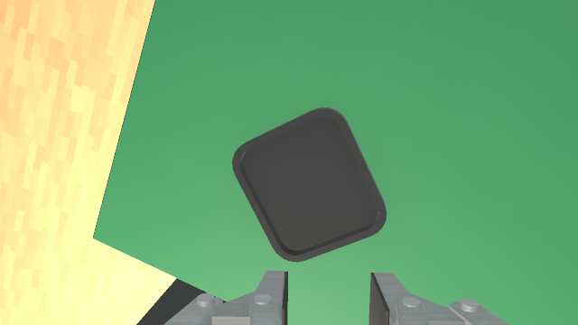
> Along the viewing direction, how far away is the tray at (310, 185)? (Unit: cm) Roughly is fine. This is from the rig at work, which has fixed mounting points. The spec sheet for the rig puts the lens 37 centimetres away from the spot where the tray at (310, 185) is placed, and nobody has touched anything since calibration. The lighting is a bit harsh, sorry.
37 centimetres
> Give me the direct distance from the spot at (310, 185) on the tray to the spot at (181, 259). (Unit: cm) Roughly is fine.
17 centimetres
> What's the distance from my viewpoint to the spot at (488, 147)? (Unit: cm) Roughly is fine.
34 centimetres
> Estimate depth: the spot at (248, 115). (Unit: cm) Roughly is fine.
37 centimetres
